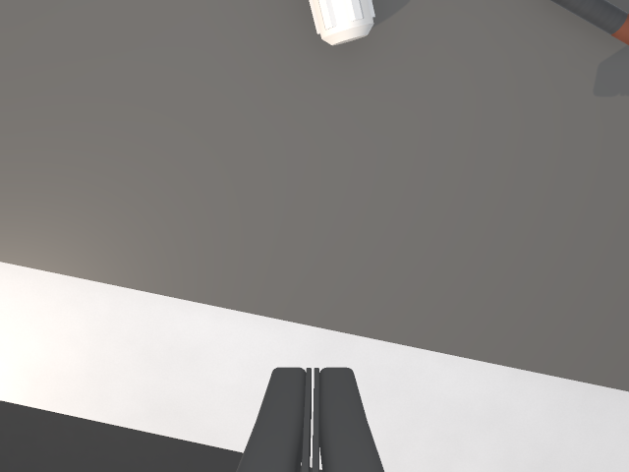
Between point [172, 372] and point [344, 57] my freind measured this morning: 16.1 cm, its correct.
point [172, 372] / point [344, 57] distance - 16.1 cm.
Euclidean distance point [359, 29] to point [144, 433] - 132 cm.
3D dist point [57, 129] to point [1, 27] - 4.1 cm.
